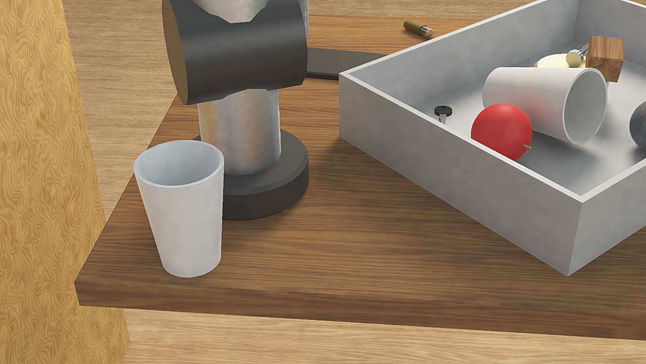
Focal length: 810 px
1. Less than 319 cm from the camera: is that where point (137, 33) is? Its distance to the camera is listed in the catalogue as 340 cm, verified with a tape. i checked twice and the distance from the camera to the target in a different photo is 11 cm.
No.
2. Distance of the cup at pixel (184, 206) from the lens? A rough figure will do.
~74 cm.
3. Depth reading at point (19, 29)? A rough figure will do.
~127 cm.
